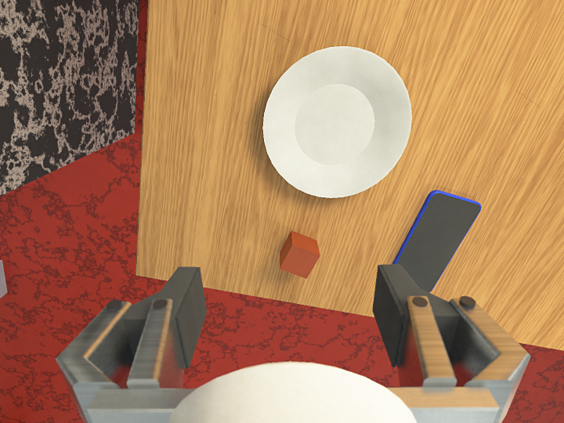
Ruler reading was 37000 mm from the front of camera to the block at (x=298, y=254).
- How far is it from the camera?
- That 37000 mm doesn't fit this picture. I'd estimate 390 mm.
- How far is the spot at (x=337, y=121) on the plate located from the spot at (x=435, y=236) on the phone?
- 201 mm
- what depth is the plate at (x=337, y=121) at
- The depth is 356 mm.
